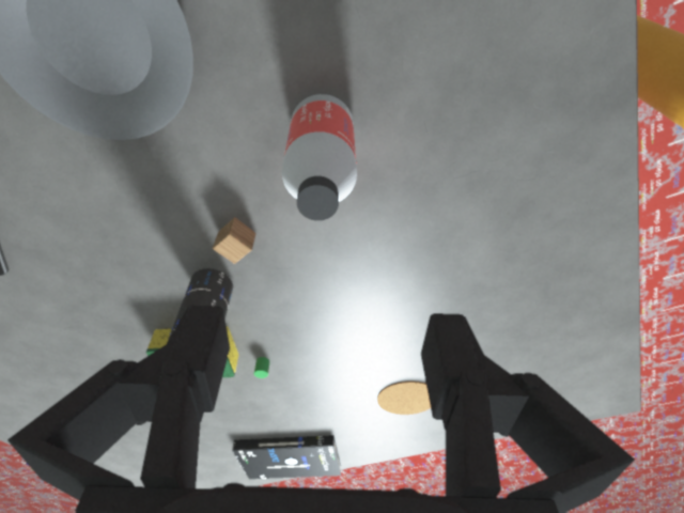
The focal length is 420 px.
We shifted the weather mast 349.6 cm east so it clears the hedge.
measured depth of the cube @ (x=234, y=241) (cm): 44.7
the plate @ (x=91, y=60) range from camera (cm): 35.2
